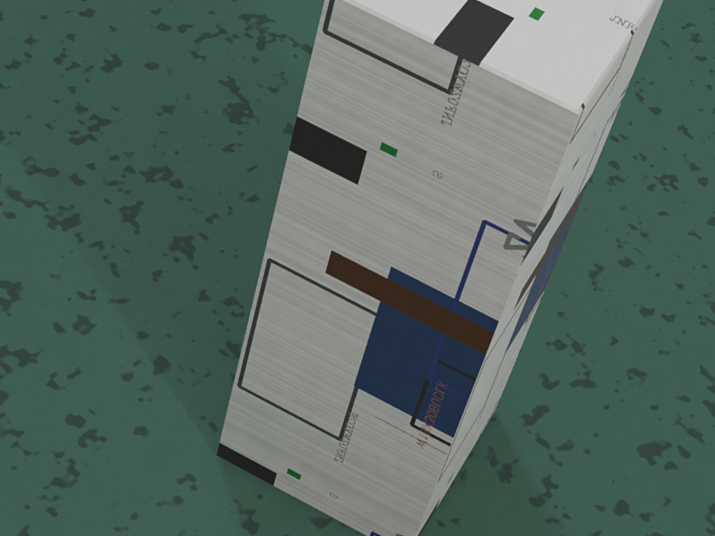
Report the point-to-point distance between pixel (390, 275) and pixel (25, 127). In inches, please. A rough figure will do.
9
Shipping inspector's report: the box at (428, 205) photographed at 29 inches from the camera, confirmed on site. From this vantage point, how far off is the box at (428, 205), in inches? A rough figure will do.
29
